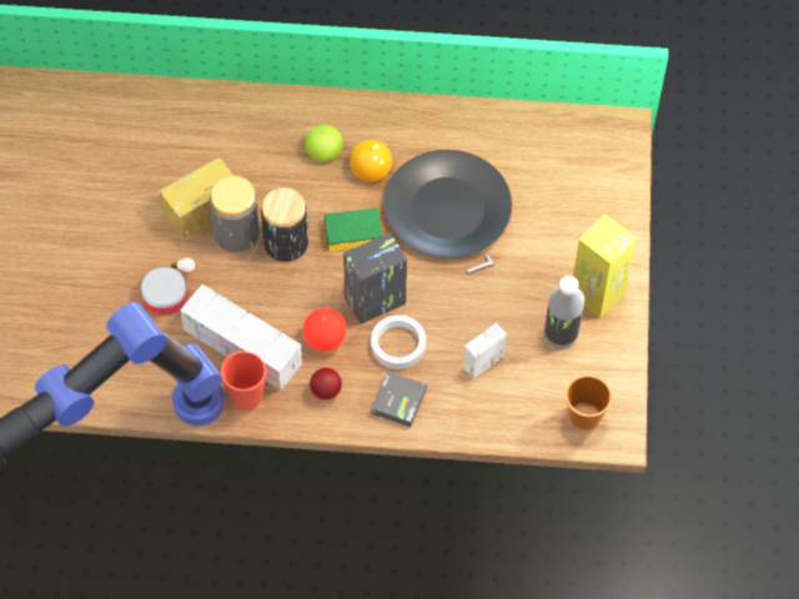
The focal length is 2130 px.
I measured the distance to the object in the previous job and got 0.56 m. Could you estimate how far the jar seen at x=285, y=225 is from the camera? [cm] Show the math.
Physical span: about 7.7 cm
Opposite edges: (263, 226), (306, 223)
Span in pixels = sqrt((306 - 263)^2 + (226 - 223)^2) = 43 px
Depth = focal length * physical span / span in pixels = 2130 * 7.7 / 43 = 381.4 cm
